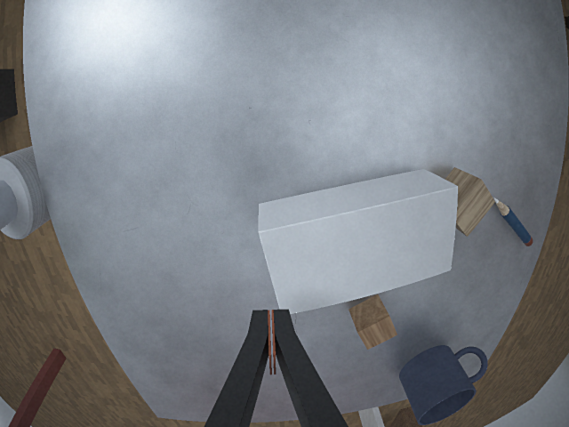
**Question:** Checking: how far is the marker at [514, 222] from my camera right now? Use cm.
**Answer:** approx. 23.9 cm

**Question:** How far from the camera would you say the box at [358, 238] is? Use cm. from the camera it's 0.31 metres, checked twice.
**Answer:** 31 cm

